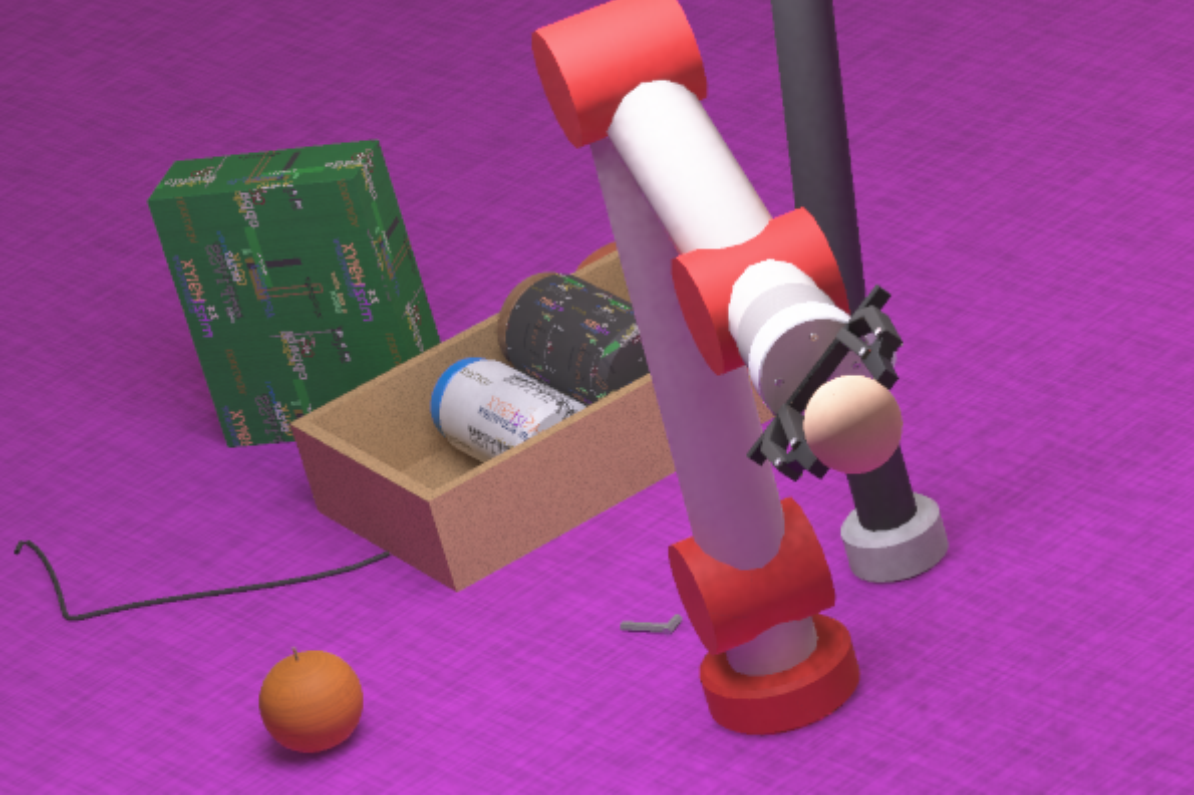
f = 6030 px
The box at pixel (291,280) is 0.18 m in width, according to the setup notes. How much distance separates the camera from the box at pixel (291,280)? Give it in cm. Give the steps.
Actual span ~ 18.0 cm (given)
Edges: (185, 316), (411, 246)
Apparent span = sqrt((411 - 185)**2 + (316 - 246)**2) = 237 px
Distance = focal length * actual span / apparent span = 6030 * 18.0 / 237 = 458.0 cm
